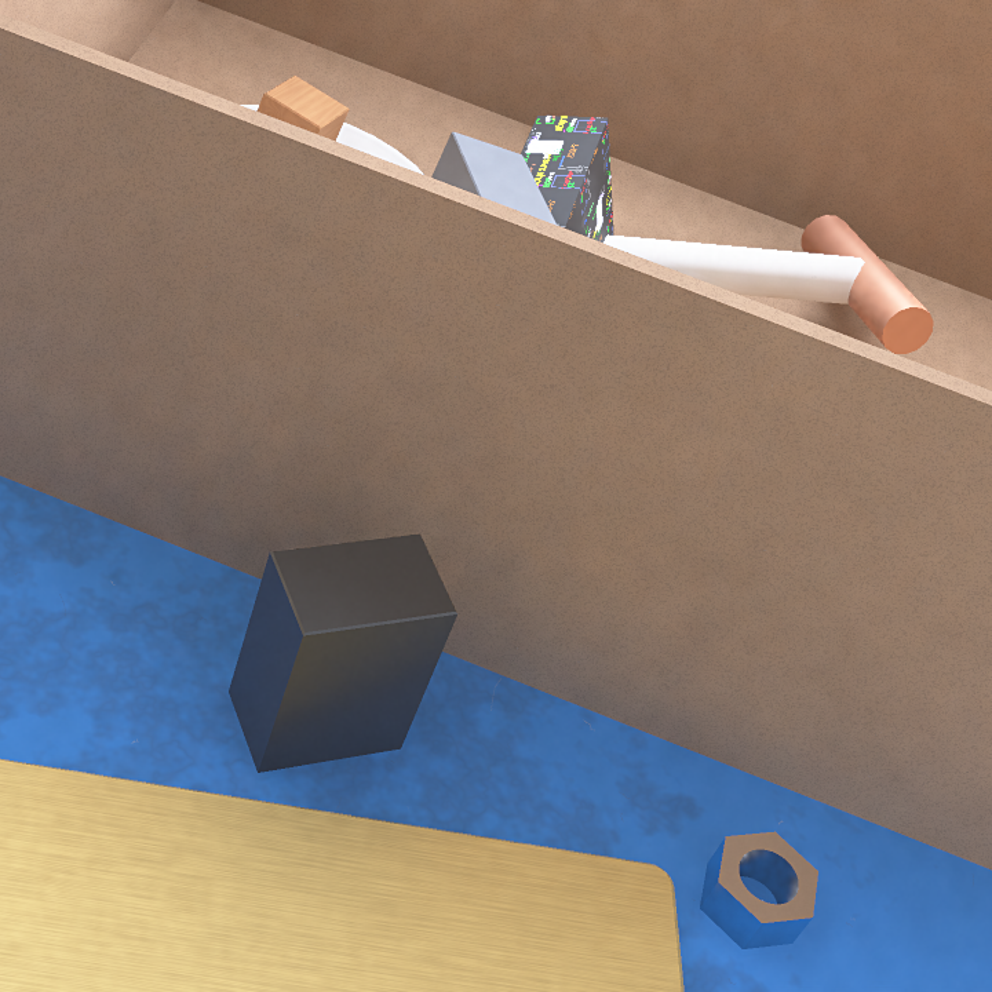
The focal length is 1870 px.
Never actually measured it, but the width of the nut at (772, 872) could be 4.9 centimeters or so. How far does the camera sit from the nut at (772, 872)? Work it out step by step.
Actual size ~ 4.3 cm
Endpoints: (717, 852), (802, 930)
Apparent size = sqrt((802 - 717)**2 + (930 - 852)**2) = 115 px
Depth = focal length * actual size / apparent size = 1870 * 4.3 / 115 = 69.9 cm
